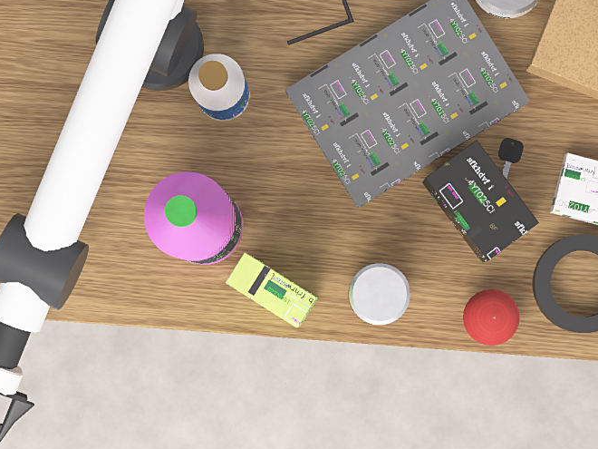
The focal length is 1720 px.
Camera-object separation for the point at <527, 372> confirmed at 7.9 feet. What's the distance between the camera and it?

7.9 feet

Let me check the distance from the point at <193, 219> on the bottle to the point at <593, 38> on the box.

1.5 feet

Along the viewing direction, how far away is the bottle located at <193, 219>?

4.6 feet

